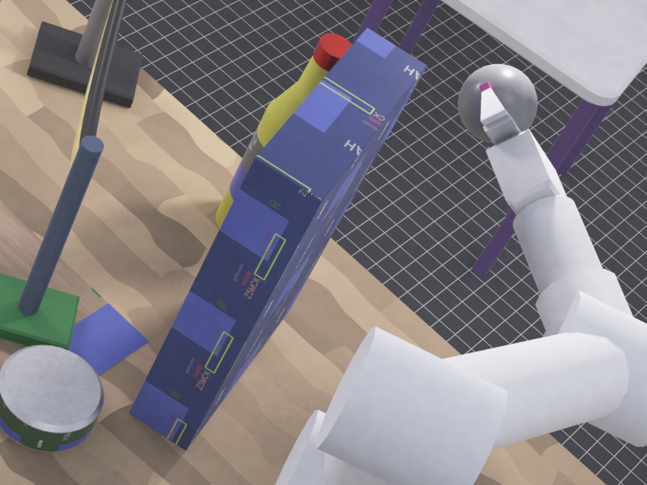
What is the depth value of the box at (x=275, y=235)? 1.243 m
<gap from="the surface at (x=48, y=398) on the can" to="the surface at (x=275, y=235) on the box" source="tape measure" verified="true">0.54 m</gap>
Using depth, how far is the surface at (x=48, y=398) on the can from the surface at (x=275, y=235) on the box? 0.54 m
